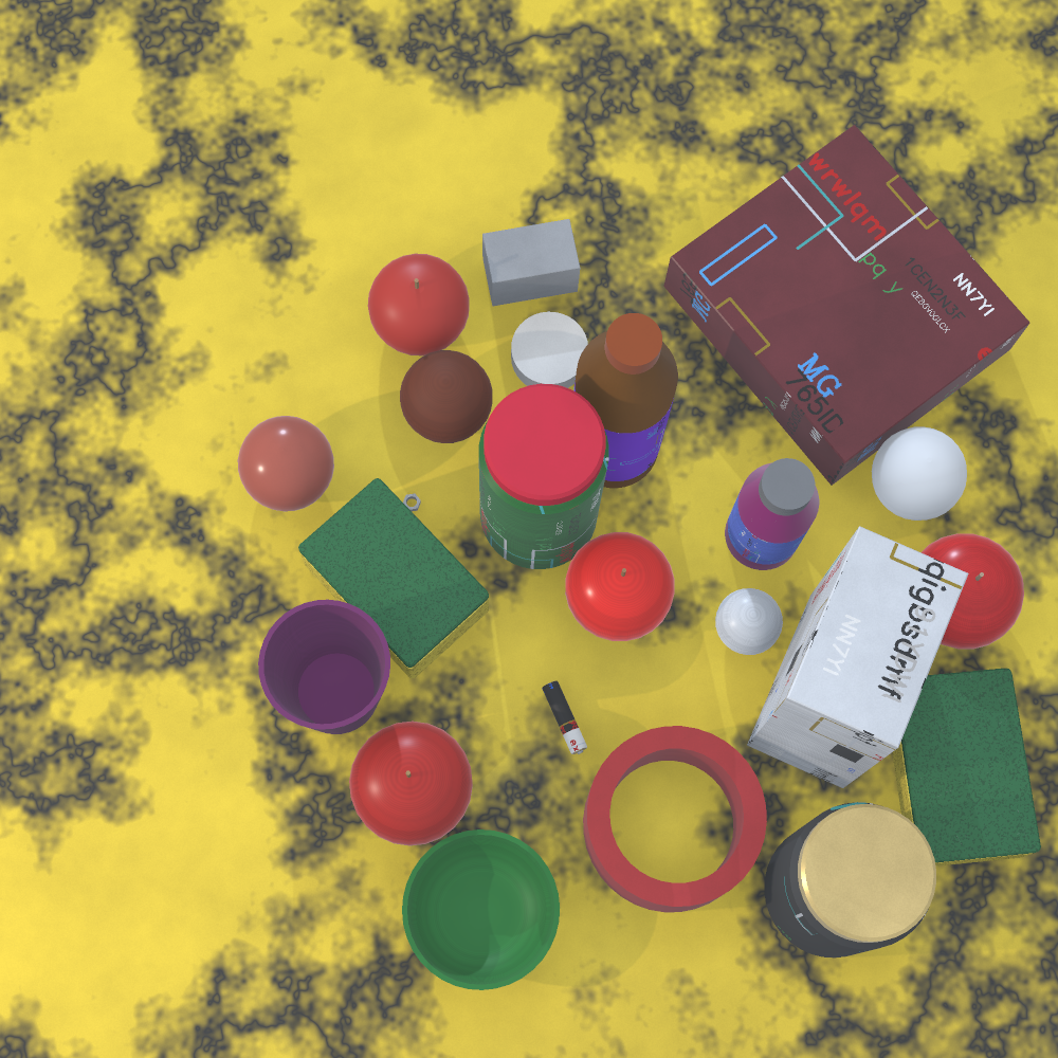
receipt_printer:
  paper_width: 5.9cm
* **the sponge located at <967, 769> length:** 10.9cm
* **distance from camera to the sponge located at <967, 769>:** 110.4cm
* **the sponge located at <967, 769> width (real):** 7.4cm
